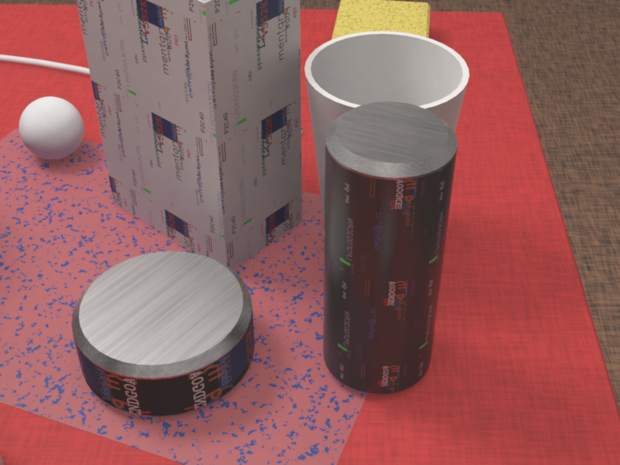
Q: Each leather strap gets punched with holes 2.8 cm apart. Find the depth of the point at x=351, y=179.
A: It's about 34 cm away.
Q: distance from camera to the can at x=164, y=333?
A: Depth: 40.1 cm.
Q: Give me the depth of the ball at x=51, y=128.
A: 54.3 cm, roughly.
